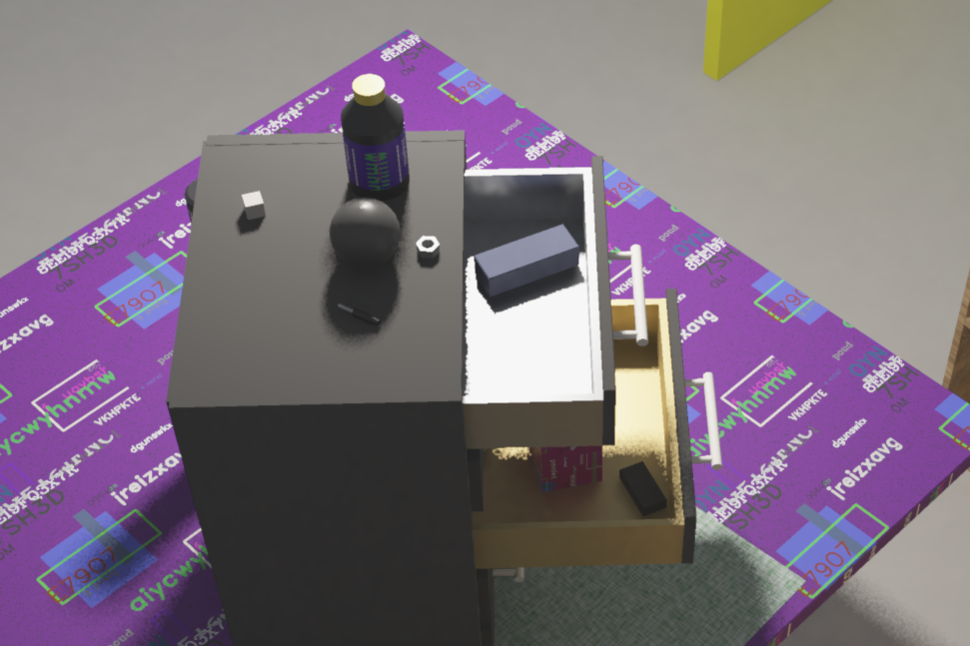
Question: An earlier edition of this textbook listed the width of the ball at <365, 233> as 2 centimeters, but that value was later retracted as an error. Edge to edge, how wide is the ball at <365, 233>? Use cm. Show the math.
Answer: Depth ≈ 171.4 cm
Opposite edges: (330, 233), (400, 233)
Size in the image = 400 − 330 = 70 px
Focal length ≈ 1830 px
Real size = depth × size in the image ÷ focal length = 171.4 × 70 ÷ 1830 = 6.6 cm
